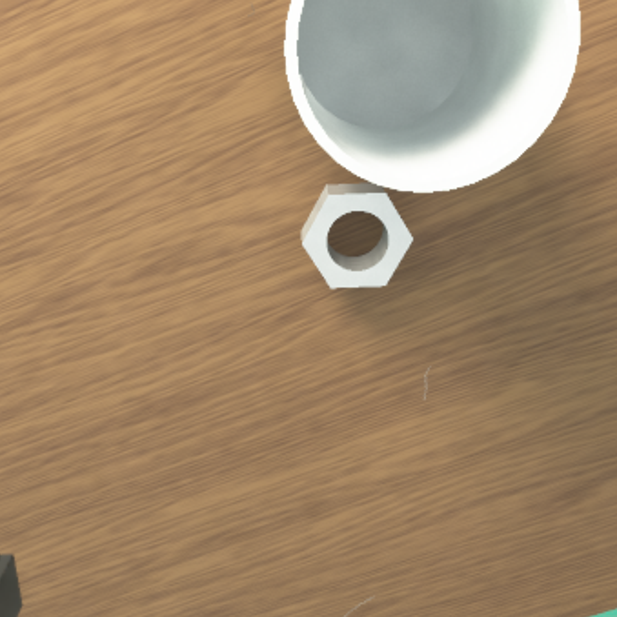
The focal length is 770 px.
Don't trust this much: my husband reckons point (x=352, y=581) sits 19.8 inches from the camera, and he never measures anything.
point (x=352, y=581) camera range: 15.4 inches
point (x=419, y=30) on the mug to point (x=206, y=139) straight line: 3.7 inches
